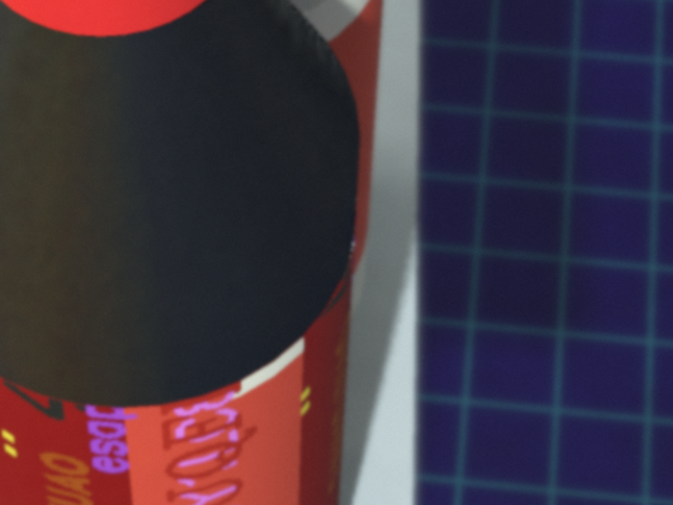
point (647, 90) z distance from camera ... 162.9 centimetres
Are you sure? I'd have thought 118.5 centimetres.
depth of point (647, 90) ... 162.9 centimetres
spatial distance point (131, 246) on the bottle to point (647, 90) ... 137.9 centimetres
